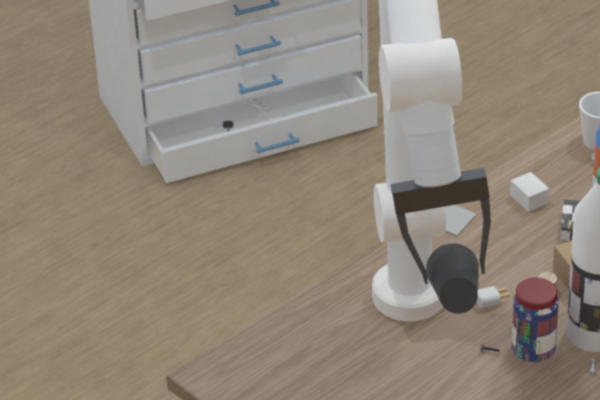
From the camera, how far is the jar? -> Looks like 329 centimeters.
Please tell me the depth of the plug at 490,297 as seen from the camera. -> Around 343 centimeters.
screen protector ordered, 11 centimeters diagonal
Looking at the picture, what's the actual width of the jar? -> Around 7 centimeters, I'd say.
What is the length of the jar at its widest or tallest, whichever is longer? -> Approximately 13 centimeters.
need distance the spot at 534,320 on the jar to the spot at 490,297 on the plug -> Straight line: 16 centimeters.
